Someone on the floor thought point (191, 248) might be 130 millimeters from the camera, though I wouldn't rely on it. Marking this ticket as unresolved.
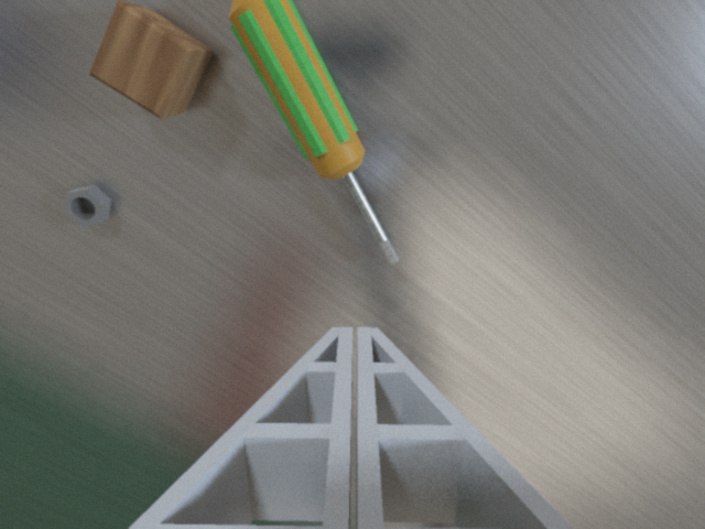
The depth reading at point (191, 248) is 177 millimeters.
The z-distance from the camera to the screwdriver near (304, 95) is 137 millimeters.
